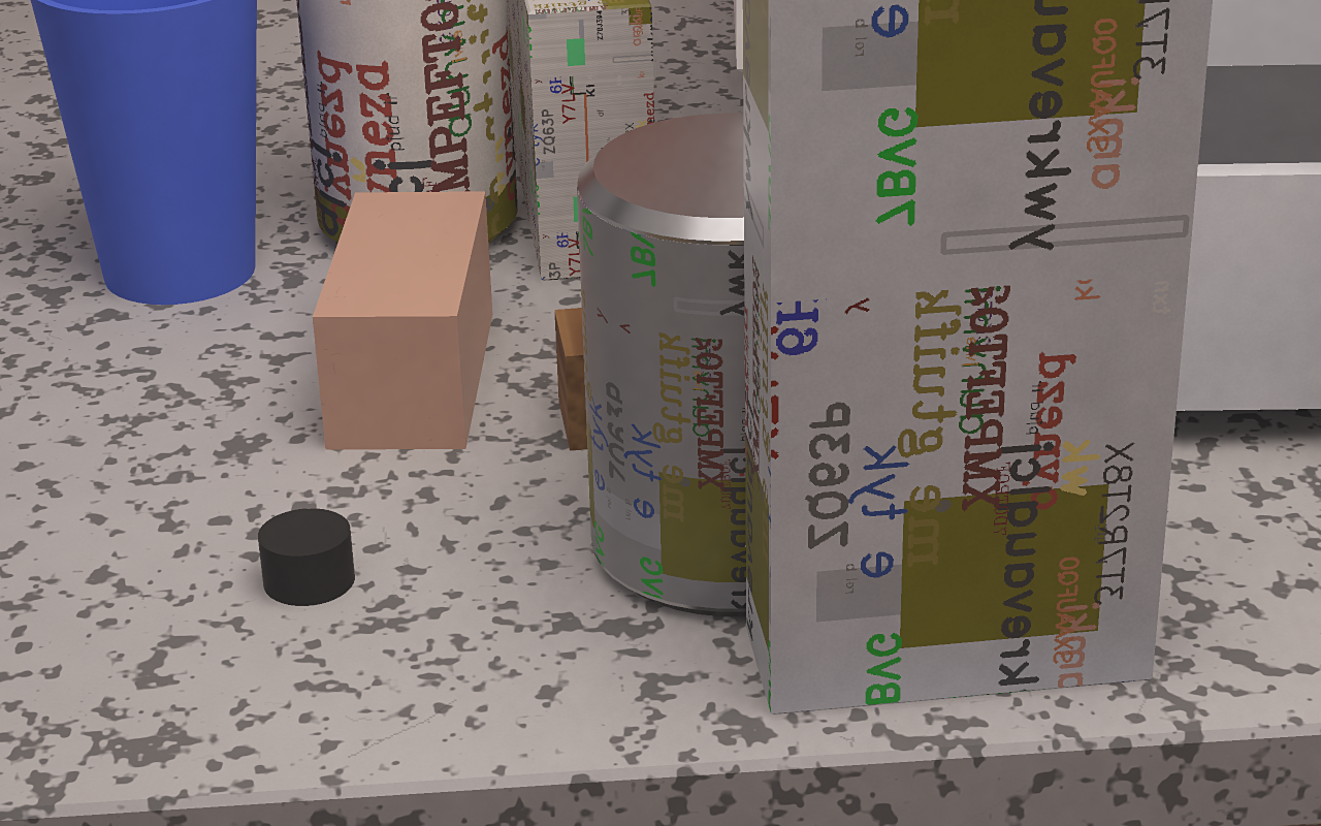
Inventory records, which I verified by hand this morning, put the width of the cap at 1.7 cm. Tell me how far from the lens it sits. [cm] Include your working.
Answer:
Physical size = 1.7 cm (given)
Edge pixels: (261, 561), (352, 552)
Size in the image = √((352 − 261)² + (561 − 552)²) = 91 px
Focal length ≈ 2460 px
Depth = focal length × physical size ÷ size in the image = 2460 × 1.7 ÷ 91 = 46.0 cm
